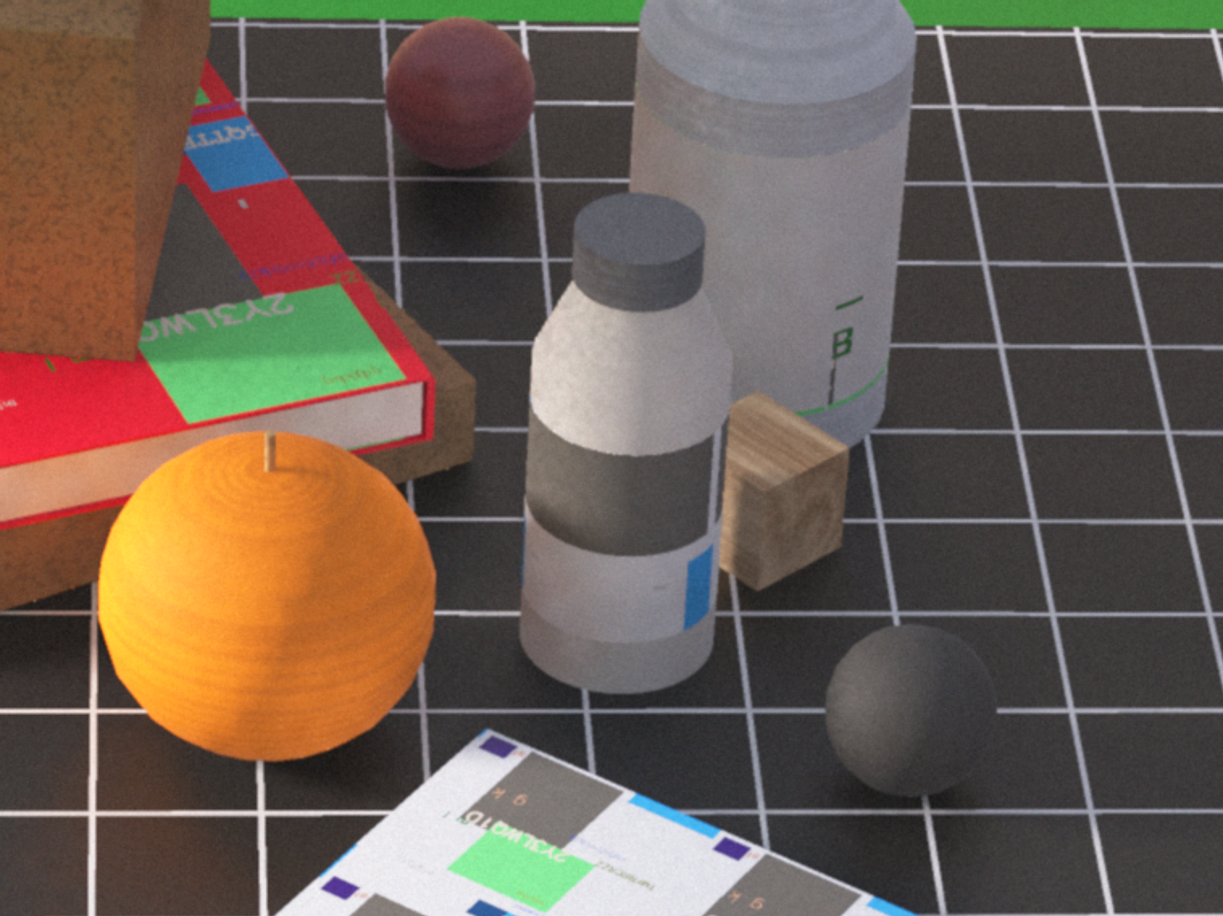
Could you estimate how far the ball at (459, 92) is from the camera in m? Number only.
1.63

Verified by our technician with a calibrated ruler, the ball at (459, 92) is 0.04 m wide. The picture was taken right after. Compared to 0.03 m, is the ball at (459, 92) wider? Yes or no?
yes

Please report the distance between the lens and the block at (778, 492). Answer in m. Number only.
1.54

